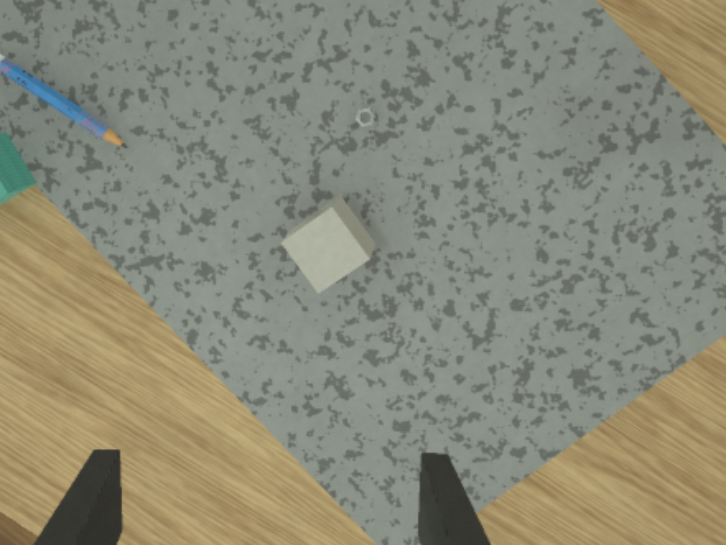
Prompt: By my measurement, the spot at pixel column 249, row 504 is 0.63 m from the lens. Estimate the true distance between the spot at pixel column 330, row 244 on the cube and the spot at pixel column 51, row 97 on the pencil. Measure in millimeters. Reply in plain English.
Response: The distance from the spot at pixel column 330, row 244 on the cube to the spot at pixel column 51, row 97 on the pencil is 212 millimetres.

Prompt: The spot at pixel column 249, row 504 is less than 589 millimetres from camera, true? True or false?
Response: false

